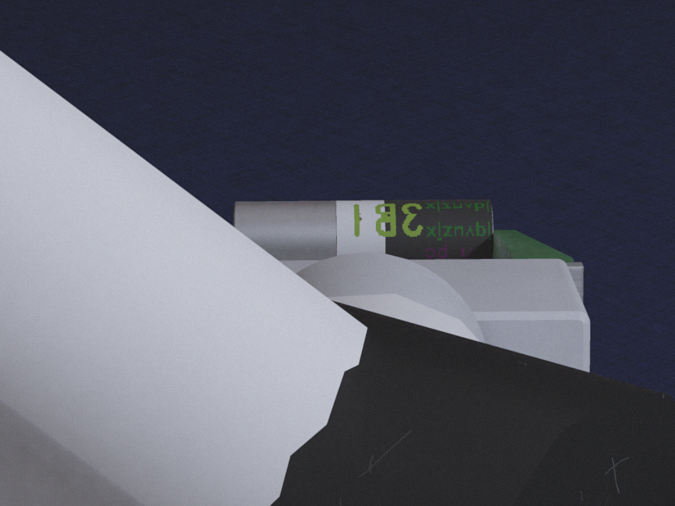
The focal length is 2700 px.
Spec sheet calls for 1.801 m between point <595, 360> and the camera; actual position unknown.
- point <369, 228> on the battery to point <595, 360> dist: 1.63 m.
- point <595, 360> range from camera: 2.338 m.
